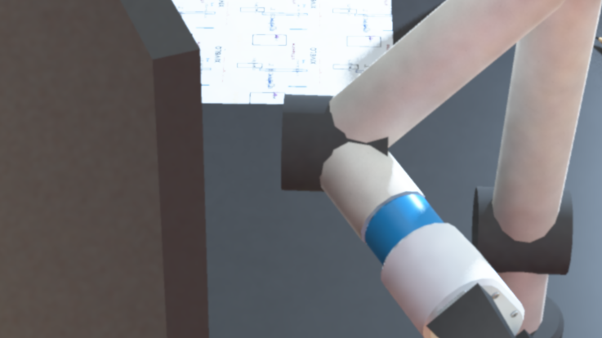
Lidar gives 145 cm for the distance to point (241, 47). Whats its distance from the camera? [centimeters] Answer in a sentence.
That's 145 cm.

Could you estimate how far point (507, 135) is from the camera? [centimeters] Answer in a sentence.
The depth is 104.4 cm.

